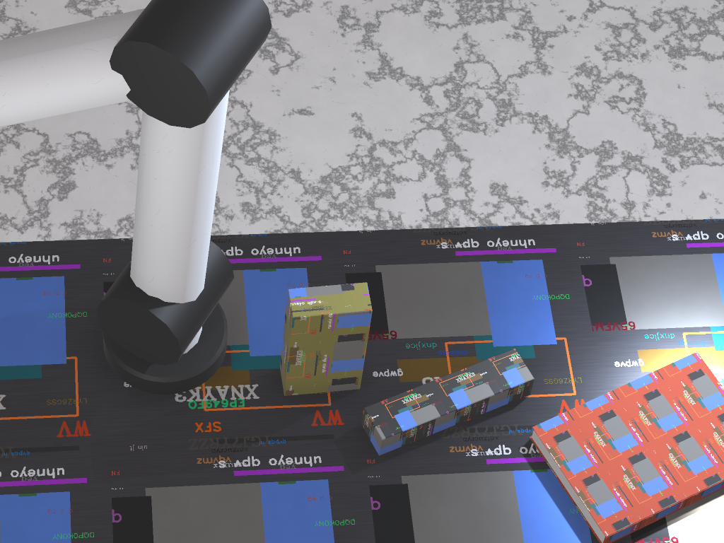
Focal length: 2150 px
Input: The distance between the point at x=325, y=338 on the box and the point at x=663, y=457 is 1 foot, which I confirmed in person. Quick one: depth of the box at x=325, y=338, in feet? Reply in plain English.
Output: The camera depth at the box at x=325, y=338 is 5.8 feet.
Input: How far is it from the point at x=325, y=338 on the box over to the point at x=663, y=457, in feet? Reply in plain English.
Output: Between the point at x=325, y=338 on the box and the point at x=663, y=457, the distance is 1 foot.
